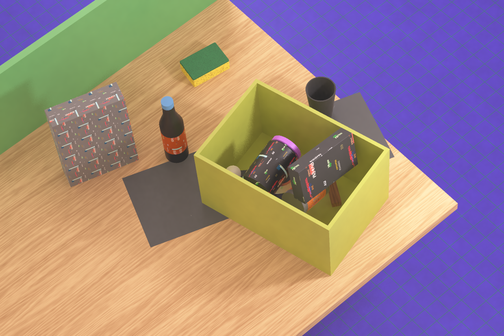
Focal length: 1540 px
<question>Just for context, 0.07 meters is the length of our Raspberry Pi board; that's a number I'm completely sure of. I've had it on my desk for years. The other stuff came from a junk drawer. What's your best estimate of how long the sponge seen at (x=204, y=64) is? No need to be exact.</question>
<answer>0.1 meters</answer>
